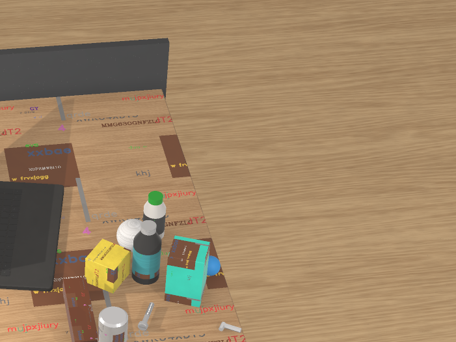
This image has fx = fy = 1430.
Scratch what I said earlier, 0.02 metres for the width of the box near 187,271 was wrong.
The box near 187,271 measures 0.08 metres across.
